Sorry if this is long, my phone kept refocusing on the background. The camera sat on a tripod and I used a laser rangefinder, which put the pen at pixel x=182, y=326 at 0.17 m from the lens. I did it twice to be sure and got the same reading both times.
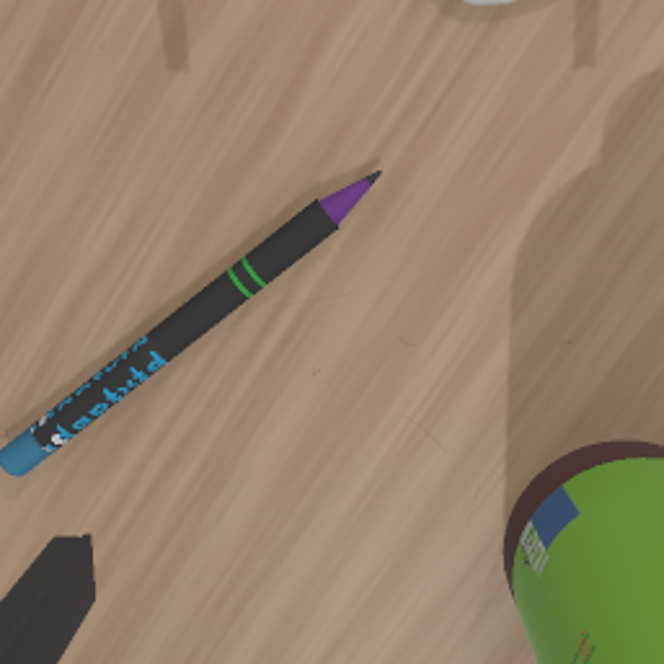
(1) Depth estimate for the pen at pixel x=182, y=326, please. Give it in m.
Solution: 0.17 m
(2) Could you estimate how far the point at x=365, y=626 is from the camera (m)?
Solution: 0.19 m
